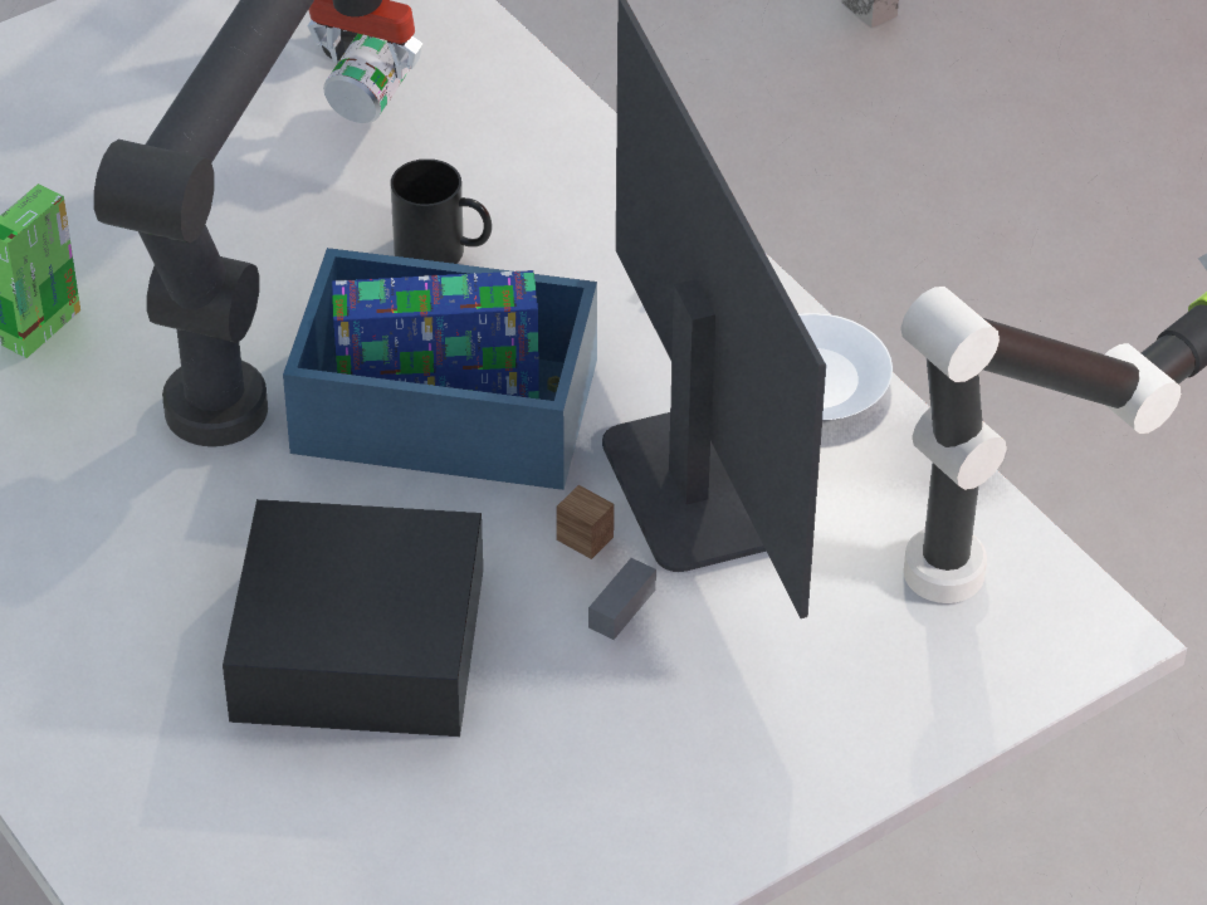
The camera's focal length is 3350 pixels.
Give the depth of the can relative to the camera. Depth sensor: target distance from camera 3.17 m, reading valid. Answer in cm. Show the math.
Distance: about 317.0 cm (your figure)
Answer: 317.0 cm
